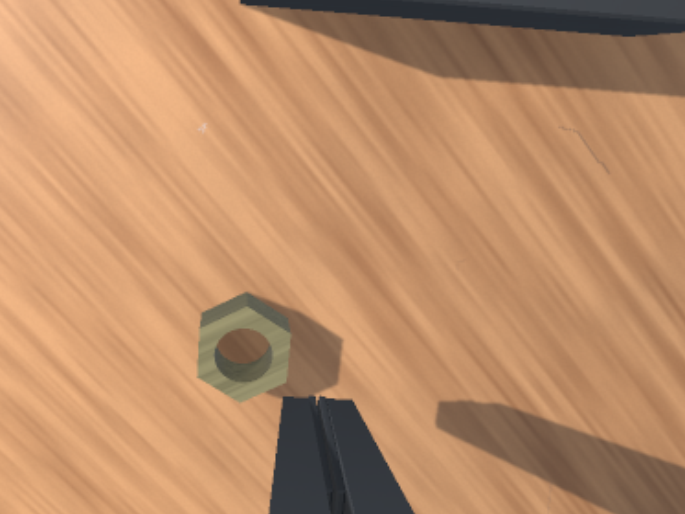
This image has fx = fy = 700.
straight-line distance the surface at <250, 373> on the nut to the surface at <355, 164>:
6.7cm
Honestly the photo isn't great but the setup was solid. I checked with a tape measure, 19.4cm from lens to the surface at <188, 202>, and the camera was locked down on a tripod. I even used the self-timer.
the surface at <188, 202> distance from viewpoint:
19.4cm
